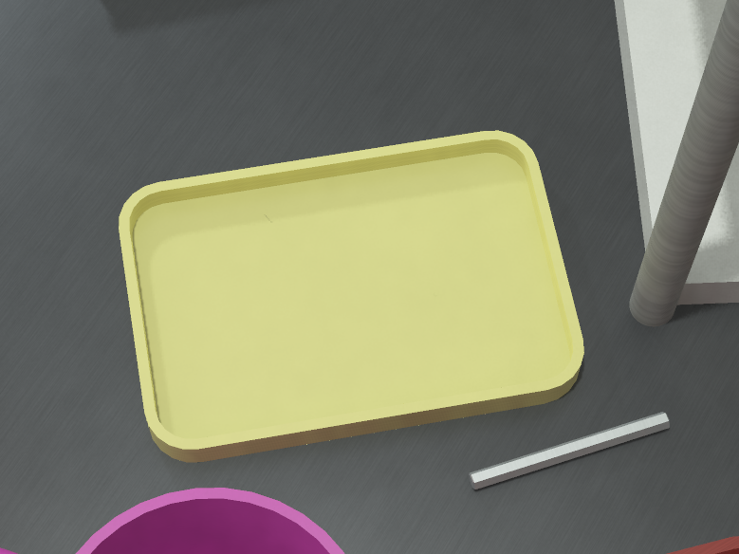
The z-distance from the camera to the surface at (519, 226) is 60.2 centimeters.
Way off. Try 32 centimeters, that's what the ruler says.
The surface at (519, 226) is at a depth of 32 centimeters.
